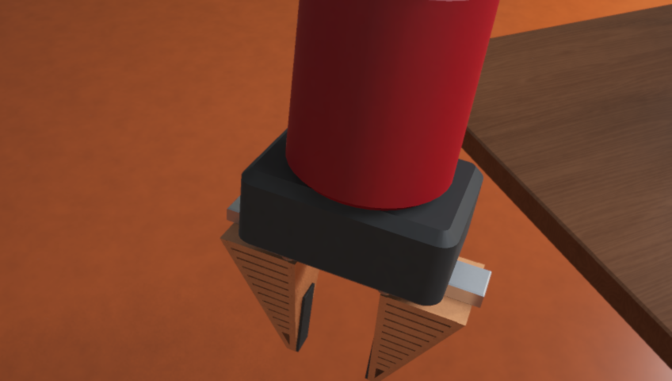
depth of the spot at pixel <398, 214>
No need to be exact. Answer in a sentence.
In camera coordinates, the spot at pixel <398, 214> has a depth of 8 inches.
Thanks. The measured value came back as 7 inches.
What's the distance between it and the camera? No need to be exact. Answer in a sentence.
Along the camera's viewing axis, the spot at pixel <398, 214> is 7 inches out.
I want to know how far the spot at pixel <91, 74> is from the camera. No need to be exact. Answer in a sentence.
Measured from the camera, the spot at pixel <91, 74> is 77 inches away.
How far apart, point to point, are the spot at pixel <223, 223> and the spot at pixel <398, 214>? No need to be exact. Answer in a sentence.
In the real scene, the spot at pixel <223, 223> and the spot at pixel <398, 214> are separated by 52 inches, point to point.
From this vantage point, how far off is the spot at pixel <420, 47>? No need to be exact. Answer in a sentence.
The z-distance from the camera to the spot at pixel <420, 47> is 6 inches.
